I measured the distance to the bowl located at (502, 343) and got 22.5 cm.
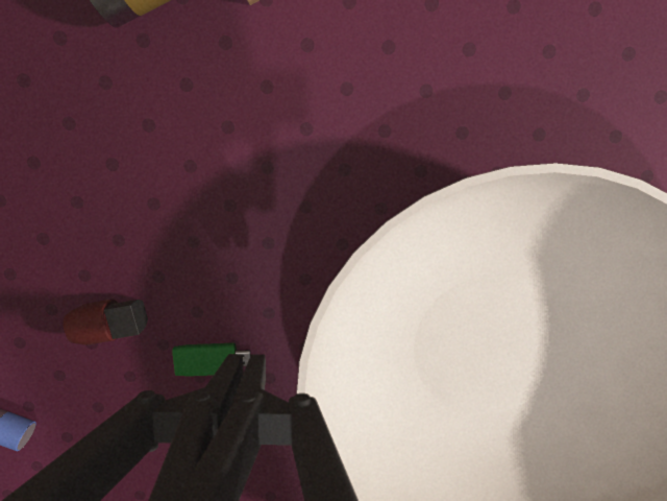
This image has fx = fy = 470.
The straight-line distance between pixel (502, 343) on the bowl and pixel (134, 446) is 16.8 cm.
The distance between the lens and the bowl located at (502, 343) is 22.5 cm.
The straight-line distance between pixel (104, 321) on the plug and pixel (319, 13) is 15.9 cm.
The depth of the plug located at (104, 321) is 20.5 cm.
